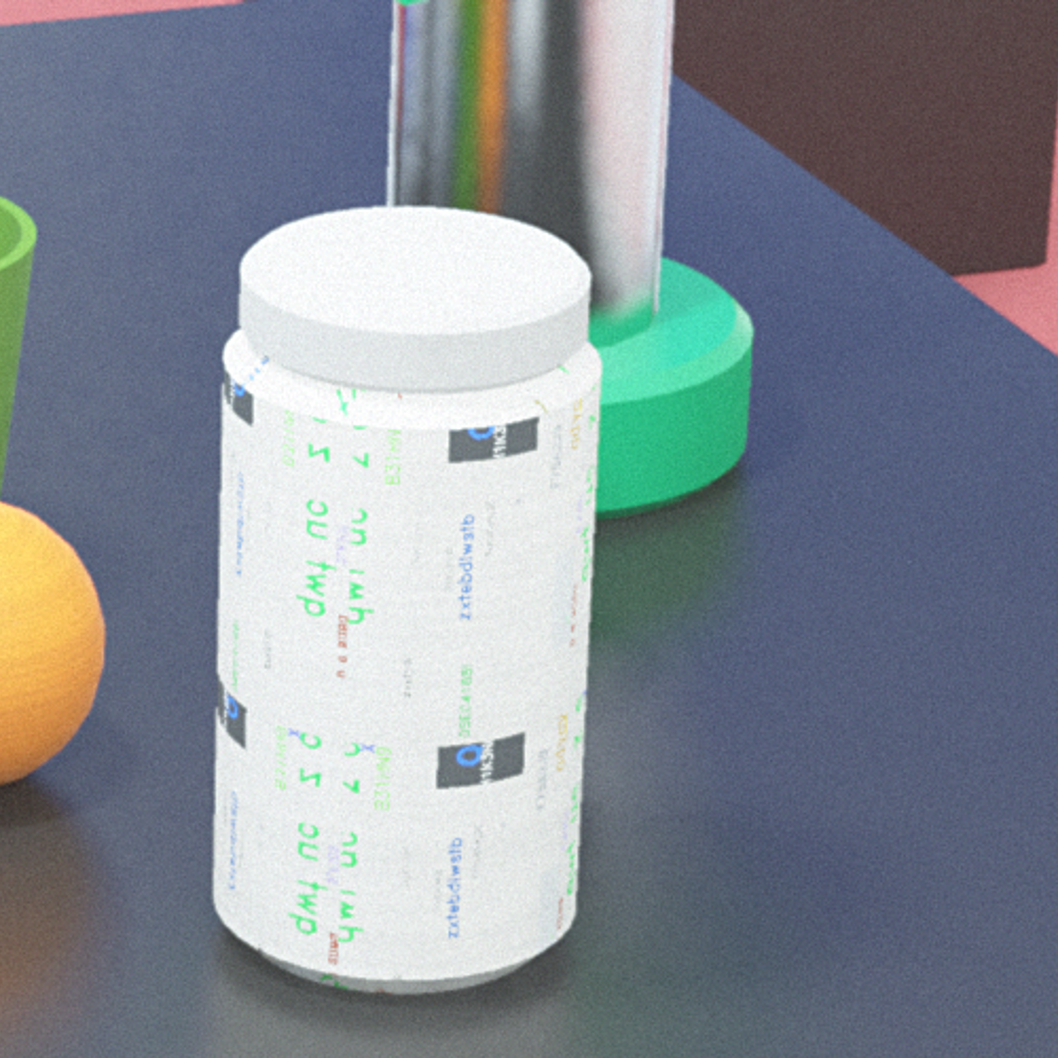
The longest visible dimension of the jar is 153 mm.
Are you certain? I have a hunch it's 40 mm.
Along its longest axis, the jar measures 153 mm.
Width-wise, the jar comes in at 71 mm.
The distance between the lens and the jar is 1125 mm.
